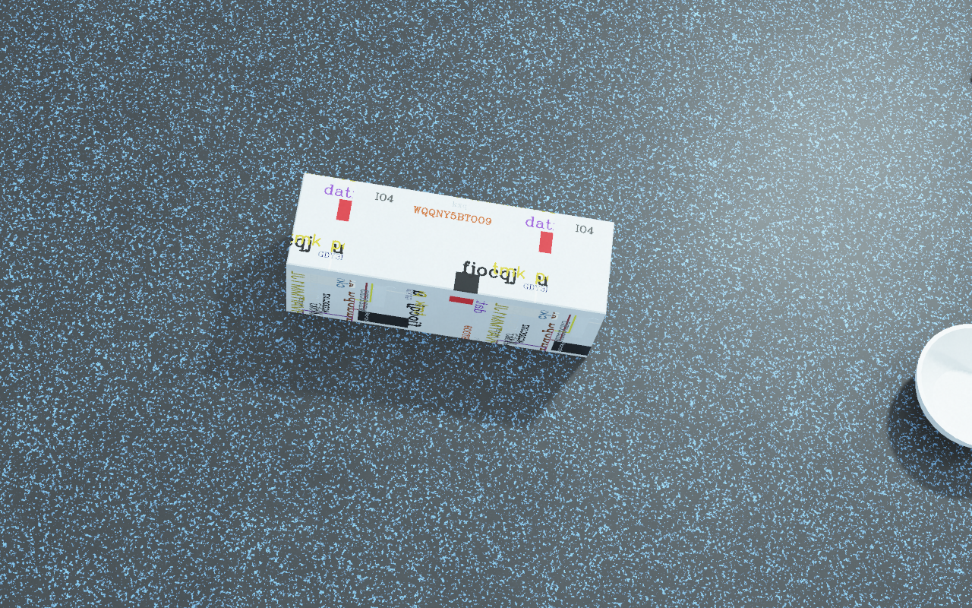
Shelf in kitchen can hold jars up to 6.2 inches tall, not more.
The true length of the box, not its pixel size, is 7.9 inches.
